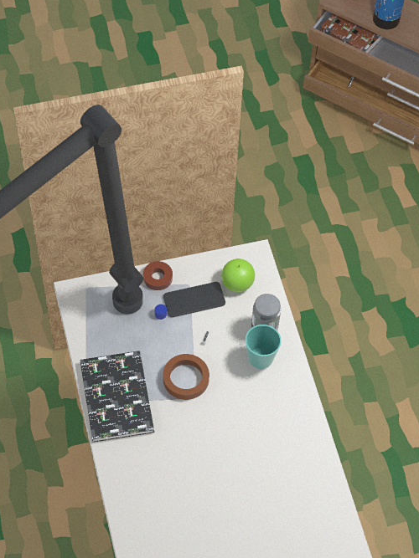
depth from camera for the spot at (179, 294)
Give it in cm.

308 cm

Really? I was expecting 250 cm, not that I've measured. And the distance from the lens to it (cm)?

308 cm

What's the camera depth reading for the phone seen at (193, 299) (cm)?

308 cm

